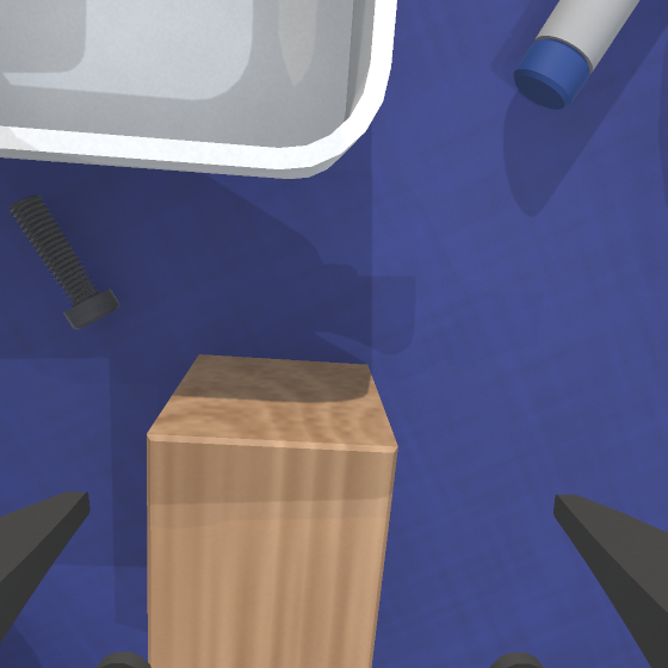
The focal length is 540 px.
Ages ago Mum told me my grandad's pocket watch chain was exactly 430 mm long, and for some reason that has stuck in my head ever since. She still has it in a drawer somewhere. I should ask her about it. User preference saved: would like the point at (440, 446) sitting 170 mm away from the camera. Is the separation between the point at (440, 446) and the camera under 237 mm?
yes
